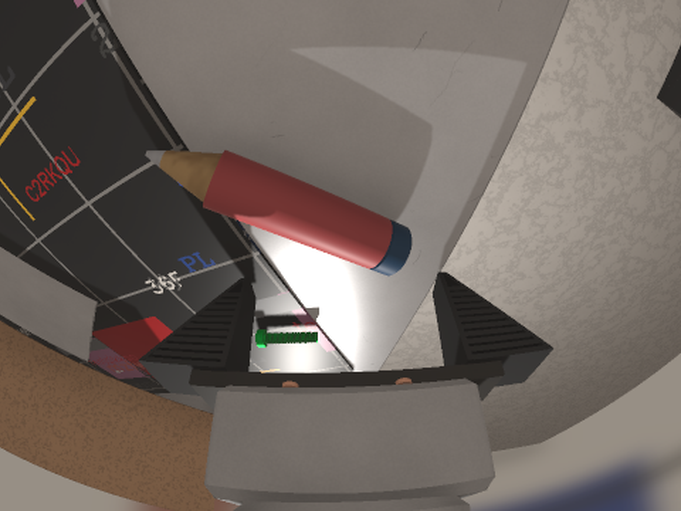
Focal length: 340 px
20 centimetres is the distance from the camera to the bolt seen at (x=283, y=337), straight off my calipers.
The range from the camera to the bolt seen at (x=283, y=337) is 20 centimetres.
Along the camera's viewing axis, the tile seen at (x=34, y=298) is 18.2 centimetres out.
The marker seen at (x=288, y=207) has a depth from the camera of 11.6 centimetres.
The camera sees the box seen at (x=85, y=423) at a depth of 23.6 centimetres.
